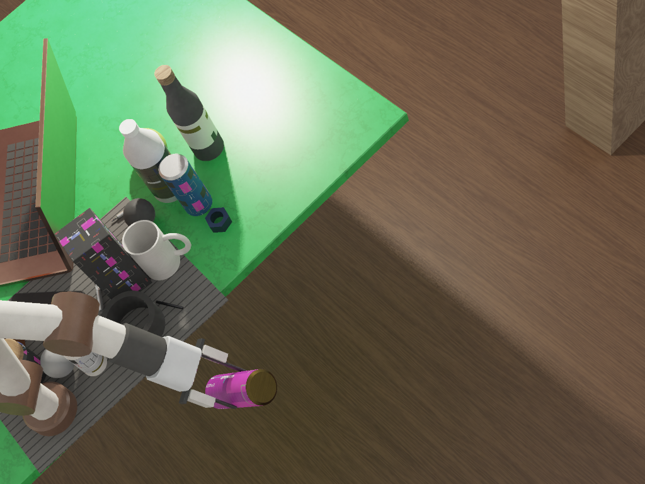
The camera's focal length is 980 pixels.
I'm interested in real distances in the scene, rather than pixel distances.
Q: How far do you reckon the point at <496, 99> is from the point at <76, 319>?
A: 1.69 m
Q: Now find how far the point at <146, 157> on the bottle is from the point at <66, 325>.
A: 0.43 m
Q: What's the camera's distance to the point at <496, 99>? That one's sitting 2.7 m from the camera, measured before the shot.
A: 2.7 m
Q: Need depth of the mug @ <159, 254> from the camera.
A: 1.64 m
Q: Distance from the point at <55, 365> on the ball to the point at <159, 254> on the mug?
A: 0.25 m
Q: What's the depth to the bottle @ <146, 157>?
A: 1.66 m
